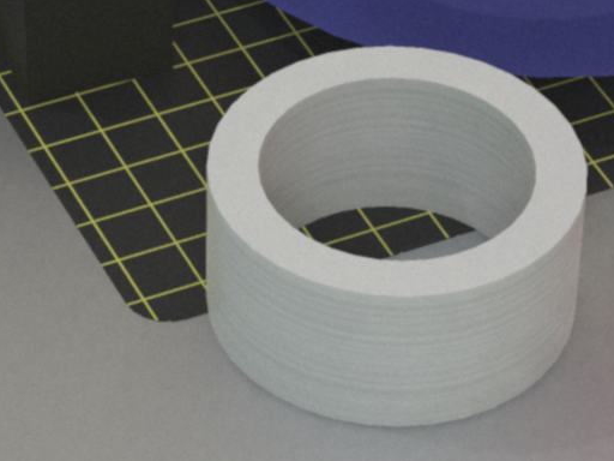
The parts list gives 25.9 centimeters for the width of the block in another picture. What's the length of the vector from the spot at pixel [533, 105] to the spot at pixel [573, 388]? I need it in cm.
8 centimeters.
